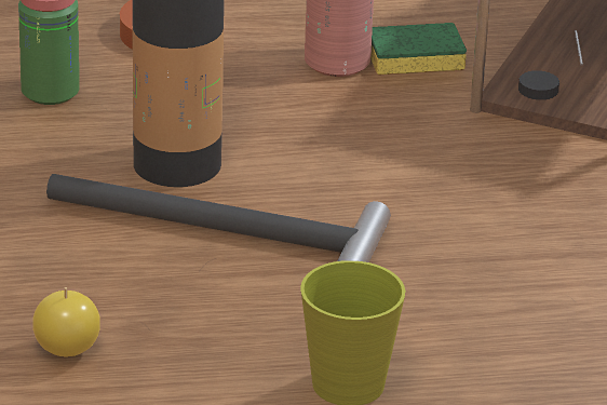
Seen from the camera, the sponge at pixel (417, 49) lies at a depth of 2.68 metres.
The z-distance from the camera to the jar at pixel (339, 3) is 2.62 metres.
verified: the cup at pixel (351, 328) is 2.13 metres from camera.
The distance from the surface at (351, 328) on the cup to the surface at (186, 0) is 0.41 metres.
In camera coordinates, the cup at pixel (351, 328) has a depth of 2.13 metres.
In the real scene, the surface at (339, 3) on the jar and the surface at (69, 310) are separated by 0.57 metres, point to point.
